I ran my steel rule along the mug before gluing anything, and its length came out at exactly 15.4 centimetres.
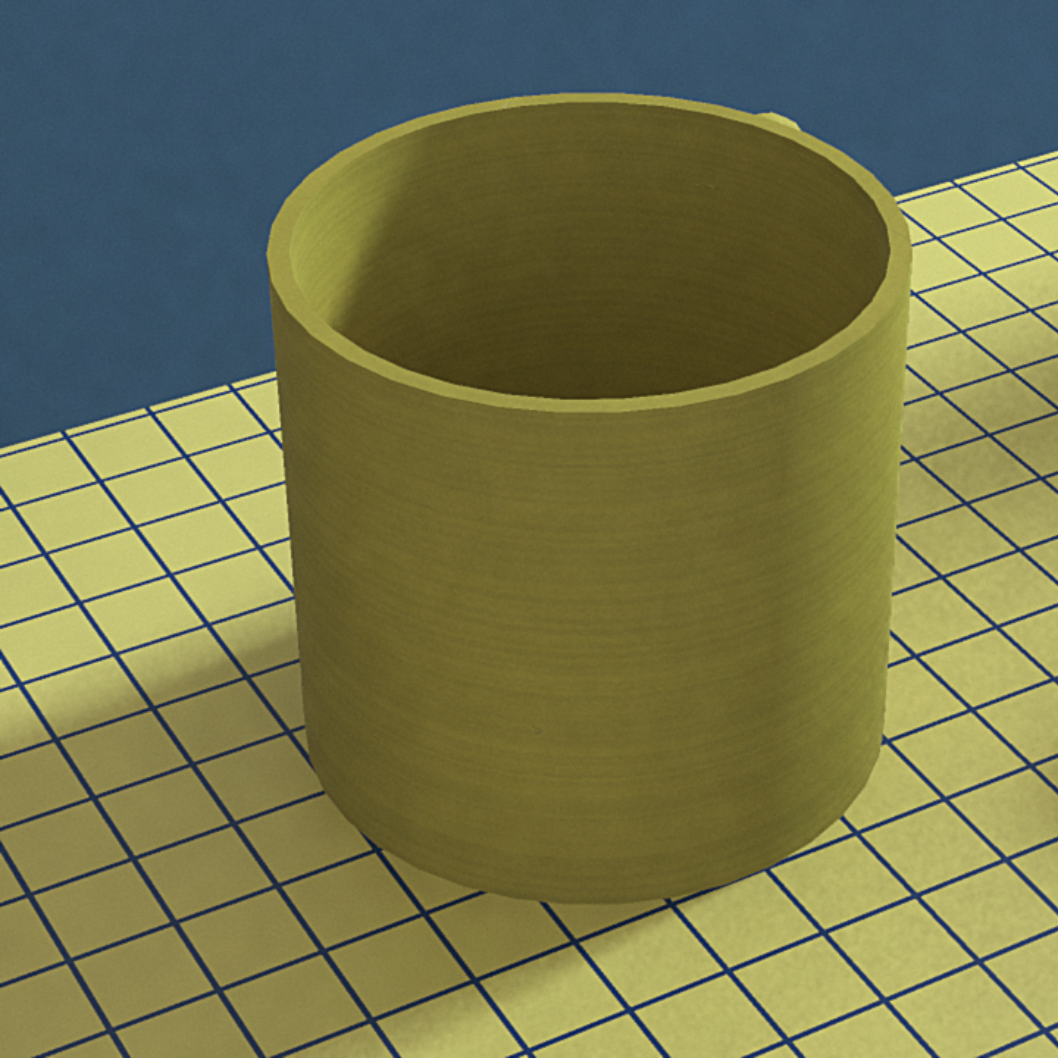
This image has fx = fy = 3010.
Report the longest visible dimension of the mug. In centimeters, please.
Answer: 15.4
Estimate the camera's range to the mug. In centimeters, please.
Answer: 50.2
